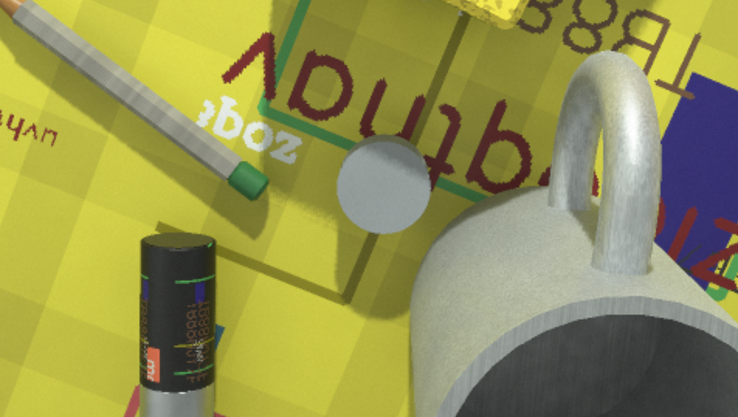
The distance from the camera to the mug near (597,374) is 28.4 cm.
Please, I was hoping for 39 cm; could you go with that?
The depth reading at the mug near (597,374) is 28.4 cm.
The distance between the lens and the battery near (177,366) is 27 cm.
